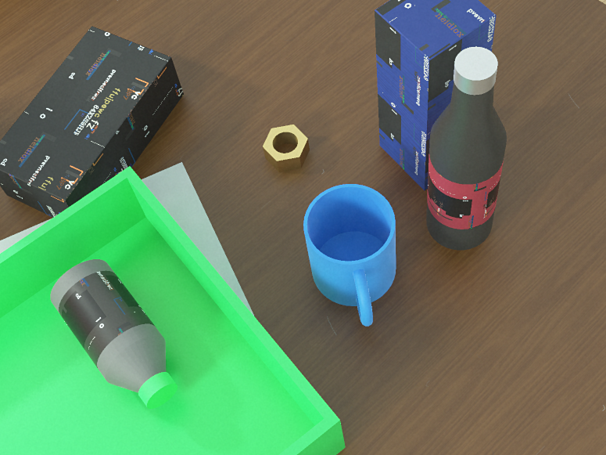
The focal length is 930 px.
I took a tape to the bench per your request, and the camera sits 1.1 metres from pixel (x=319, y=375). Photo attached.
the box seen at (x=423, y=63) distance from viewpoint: 0.99 metres.
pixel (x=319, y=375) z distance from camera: 1.1 metres.
